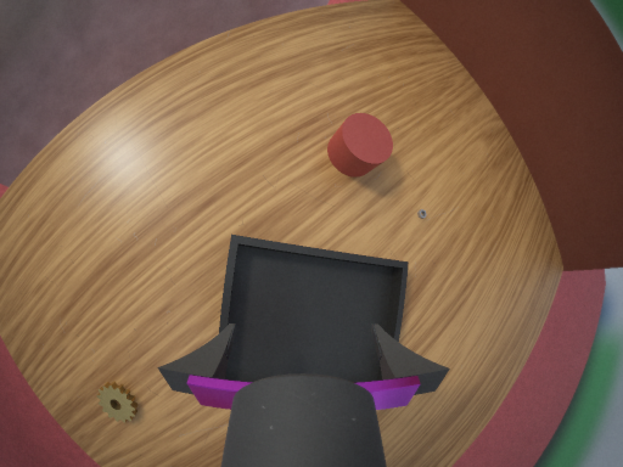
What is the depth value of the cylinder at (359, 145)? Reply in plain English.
Its depth is about 22.3 centimetres.
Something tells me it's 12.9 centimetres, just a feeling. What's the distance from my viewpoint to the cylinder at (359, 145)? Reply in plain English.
Looks like 22.3 centimetres.
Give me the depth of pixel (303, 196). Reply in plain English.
It's 24.4 centimetres away.
